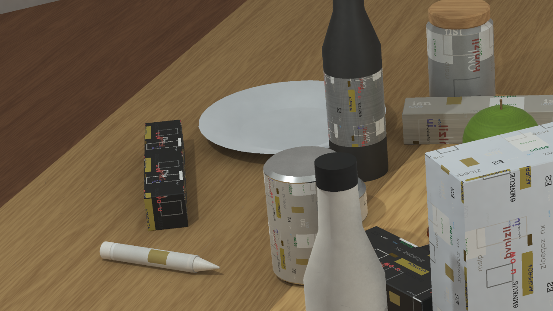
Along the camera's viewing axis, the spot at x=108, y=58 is 3924 mm out.
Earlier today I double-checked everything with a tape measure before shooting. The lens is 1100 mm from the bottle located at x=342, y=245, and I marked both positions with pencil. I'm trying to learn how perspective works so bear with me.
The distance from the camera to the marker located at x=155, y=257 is 1454 mm.
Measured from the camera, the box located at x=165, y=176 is 1561 mm away.
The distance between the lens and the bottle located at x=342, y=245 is 1100 mm.
